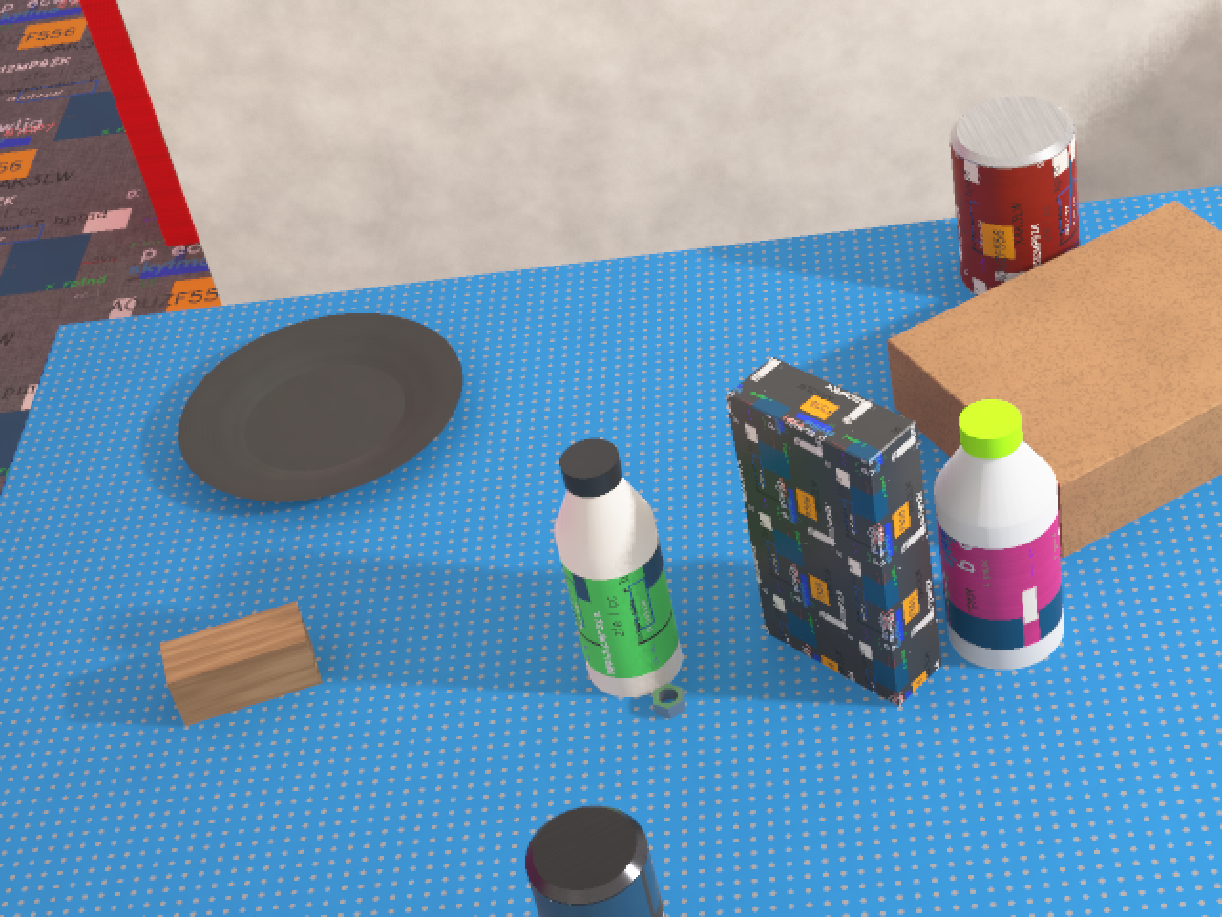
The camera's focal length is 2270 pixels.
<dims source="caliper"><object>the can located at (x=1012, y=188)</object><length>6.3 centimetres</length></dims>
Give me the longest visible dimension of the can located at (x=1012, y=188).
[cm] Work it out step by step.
Physical size = 6.3 cm (as stated)
No estimate is needed, so the answer is 6.3 cm.
